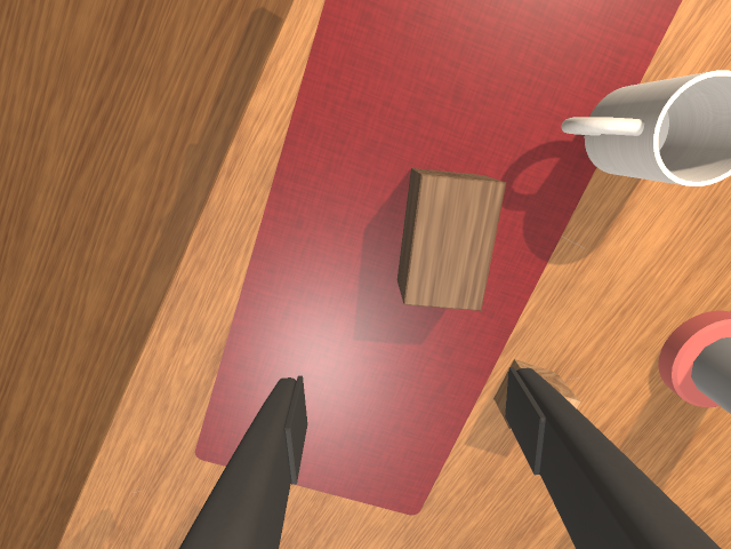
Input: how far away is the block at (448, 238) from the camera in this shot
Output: roughly 30 cm
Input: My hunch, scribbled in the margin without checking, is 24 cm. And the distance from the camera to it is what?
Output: roughly 30 cm
